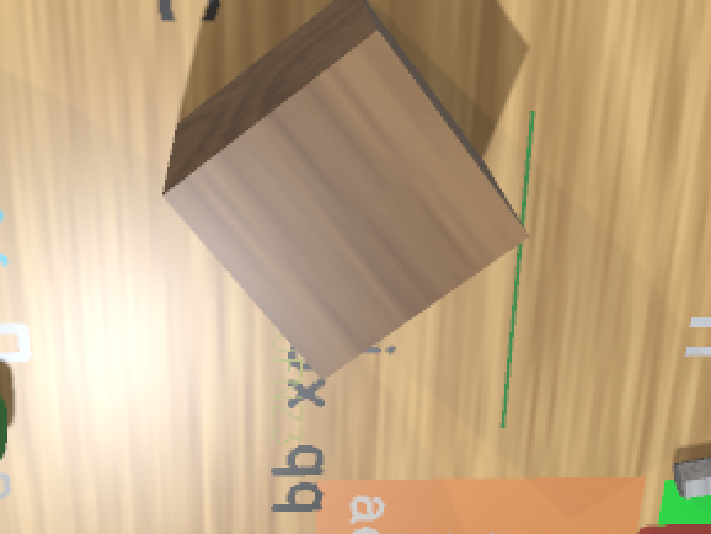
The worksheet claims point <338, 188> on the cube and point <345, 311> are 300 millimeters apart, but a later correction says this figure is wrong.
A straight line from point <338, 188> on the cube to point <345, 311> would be 14 millimeters long.
